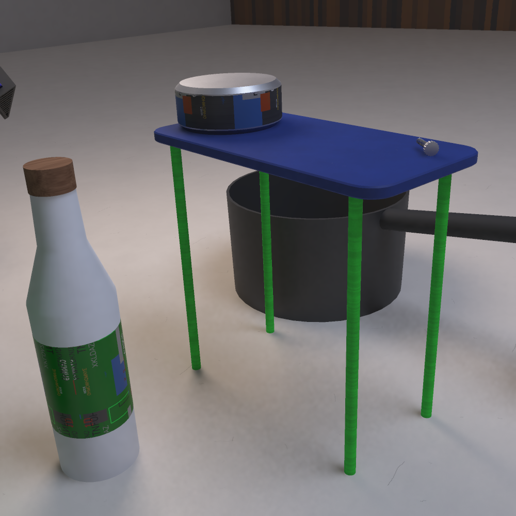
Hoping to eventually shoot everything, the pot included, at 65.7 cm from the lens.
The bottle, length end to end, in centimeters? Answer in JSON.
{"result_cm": 23.5}
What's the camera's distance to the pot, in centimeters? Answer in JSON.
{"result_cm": 62.8}
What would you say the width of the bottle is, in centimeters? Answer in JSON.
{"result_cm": 5.8}
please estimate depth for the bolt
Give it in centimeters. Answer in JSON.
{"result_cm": 40.8}
